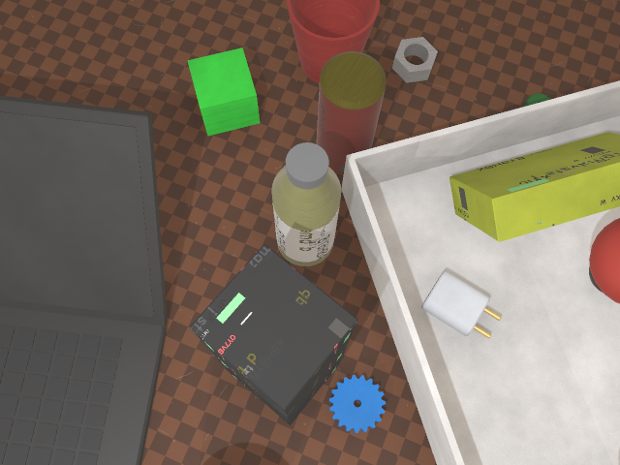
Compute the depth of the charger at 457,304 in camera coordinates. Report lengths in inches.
22.3

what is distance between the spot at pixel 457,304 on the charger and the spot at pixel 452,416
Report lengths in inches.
3.7

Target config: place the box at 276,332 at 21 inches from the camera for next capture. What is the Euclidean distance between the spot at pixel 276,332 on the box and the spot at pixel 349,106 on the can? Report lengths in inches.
8.2

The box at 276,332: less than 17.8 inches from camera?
Yes.

